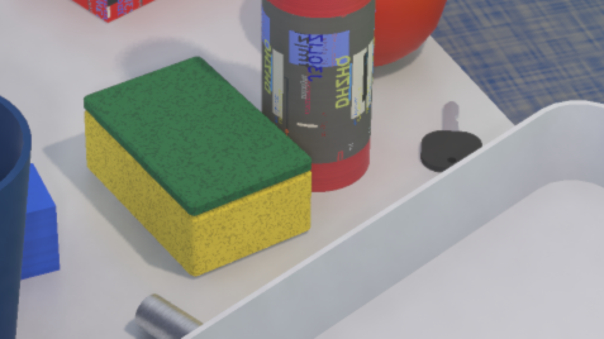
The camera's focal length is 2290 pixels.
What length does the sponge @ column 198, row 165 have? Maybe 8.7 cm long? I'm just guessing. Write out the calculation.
Distance ≈ 92.8 cm
Opposite edges: (122, 82), (276, 243)
Size in pixels = √((276 - 122)² + (243 - 82)²) = 223 px
True size = distance · size in pixels / focal length = 92.8 · 223 / 2290 = 9.0 cm
